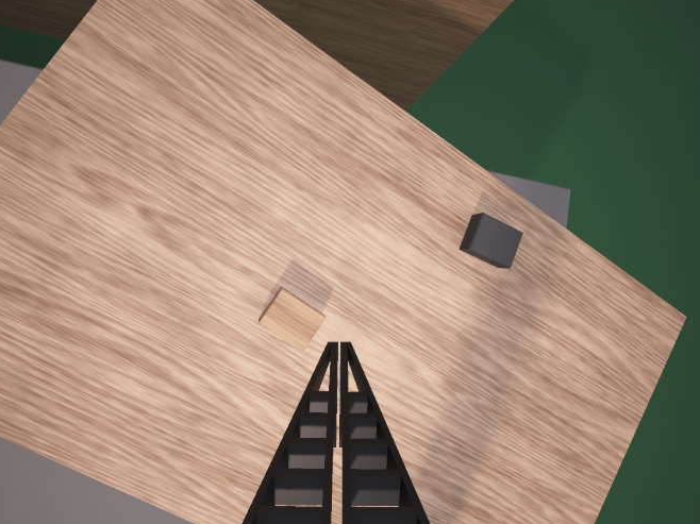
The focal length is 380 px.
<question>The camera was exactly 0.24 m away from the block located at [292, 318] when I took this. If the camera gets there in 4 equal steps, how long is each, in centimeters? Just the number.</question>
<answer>6</answer>
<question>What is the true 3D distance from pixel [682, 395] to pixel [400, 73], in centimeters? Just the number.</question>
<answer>108.4</answer>
